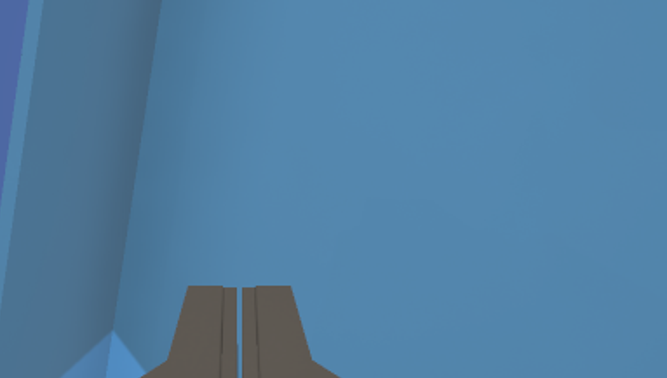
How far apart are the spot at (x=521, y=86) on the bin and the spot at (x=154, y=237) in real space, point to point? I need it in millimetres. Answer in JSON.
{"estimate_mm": 113}
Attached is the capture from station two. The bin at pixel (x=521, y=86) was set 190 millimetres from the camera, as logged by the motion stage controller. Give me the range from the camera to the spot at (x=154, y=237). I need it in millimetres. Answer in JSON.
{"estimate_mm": 202}
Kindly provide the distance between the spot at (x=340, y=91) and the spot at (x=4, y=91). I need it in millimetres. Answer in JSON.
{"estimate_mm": 101}
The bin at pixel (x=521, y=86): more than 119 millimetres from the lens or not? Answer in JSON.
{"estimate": true}
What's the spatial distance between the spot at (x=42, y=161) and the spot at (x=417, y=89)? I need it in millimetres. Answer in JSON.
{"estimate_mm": 98}
